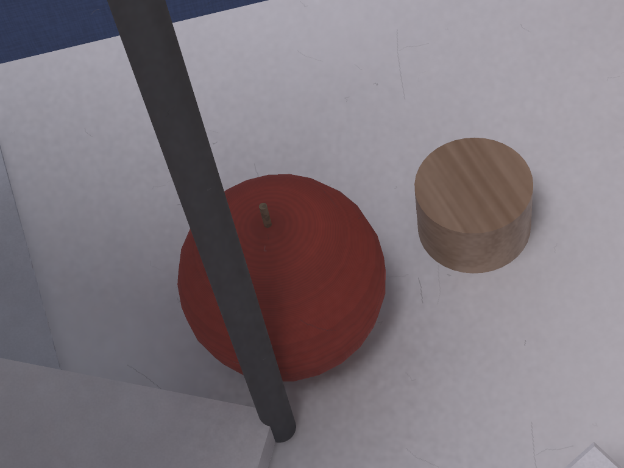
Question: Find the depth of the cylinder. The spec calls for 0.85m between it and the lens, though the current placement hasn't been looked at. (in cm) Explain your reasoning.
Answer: Real size: about 4.0 cm
Edges: (416, 205), (531, 205)
Size in pixels = 531 - 416 = 115 px
Focal length: about 1210 px
Depth = focal length * real size / size in pixels = 1210 * 4.0 / 115 = 42.1 cm
